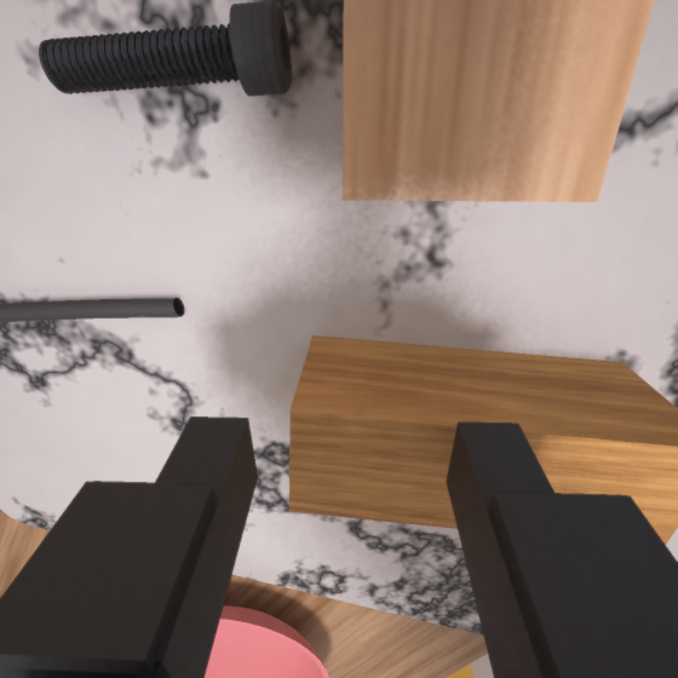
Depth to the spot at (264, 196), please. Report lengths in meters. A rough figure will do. 0.12 m
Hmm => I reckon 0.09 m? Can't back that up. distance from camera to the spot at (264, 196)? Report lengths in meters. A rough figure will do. 0.12 m
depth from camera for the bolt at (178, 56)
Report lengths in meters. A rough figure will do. 0.09 m
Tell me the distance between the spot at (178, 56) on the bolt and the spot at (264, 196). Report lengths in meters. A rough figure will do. 0.04 m
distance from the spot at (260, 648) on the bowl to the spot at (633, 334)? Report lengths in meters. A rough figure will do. 0.26 m
